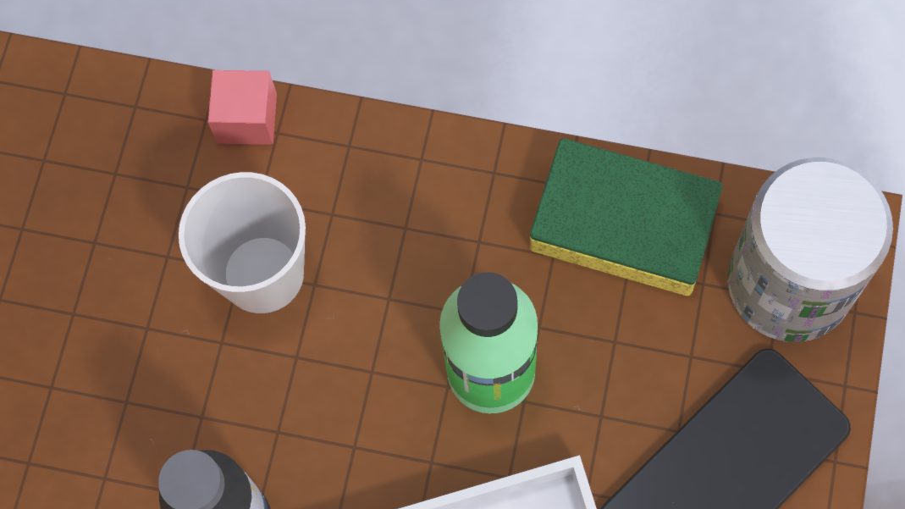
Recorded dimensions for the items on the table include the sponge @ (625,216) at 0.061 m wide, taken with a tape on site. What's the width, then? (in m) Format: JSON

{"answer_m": 0.061}

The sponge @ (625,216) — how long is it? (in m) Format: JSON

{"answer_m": 0.087}

